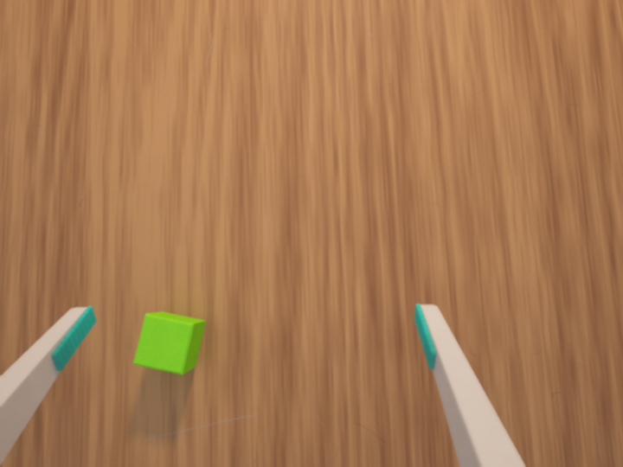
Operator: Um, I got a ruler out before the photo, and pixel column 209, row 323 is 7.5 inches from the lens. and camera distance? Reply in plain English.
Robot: The depth is 7.5 inches.
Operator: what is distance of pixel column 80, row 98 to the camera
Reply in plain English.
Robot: The depth is 8.1 inches.
